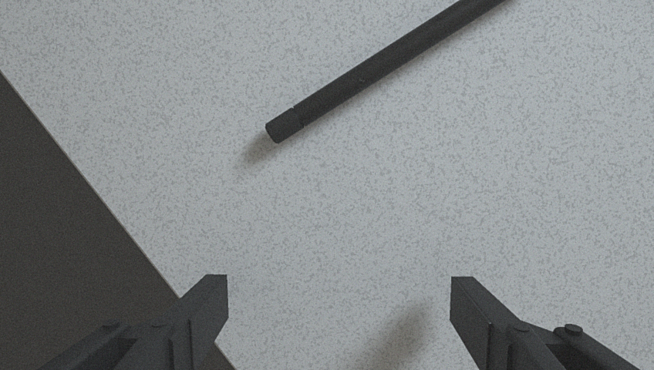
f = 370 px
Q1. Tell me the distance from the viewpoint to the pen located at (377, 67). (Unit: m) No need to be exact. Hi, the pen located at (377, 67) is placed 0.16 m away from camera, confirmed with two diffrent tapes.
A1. 0.16

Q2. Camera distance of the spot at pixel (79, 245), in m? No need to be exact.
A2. 1.02

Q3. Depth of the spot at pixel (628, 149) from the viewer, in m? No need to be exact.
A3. 0.17

